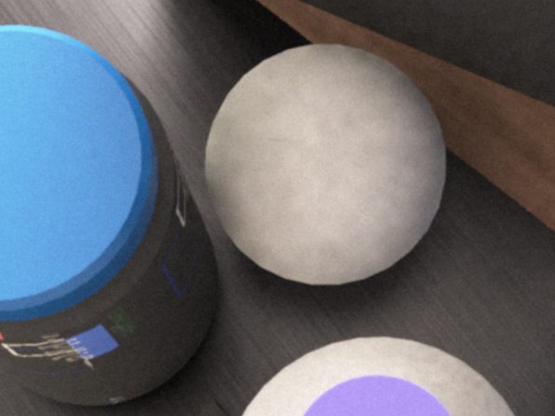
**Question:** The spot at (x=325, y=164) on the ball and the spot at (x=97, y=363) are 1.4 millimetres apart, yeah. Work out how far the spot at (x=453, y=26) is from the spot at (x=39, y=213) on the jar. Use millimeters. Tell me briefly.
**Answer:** Roughly 159 millimetres.

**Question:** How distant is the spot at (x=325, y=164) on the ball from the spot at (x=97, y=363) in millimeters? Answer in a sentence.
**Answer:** Roughly 77 millimetres. The 1.4 millimetres figure must have the wrong number or unit.

